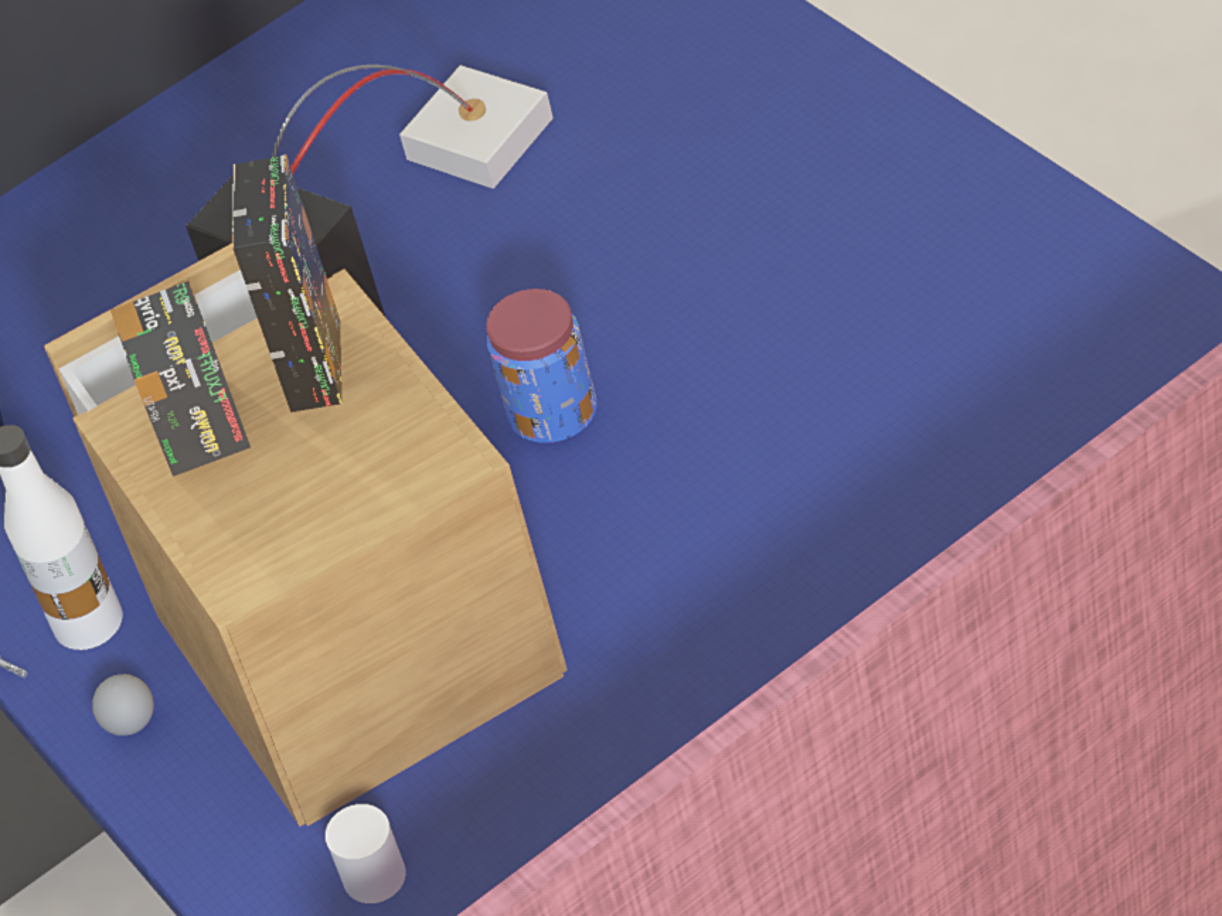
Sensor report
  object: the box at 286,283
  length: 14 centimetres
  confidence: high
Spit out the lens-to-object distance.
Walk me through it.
Physical span = 14.0 cm (your figure)
Endpoints: (246, 162), (326, 405)
Span in the image = √((326 - 246)² + (405 - 162)²) = 256 px
Focal length ≈ 3180 px
Distance = focal length × physical span / span in the image = 3180 × 14.0 / 256 = 173.9 cm
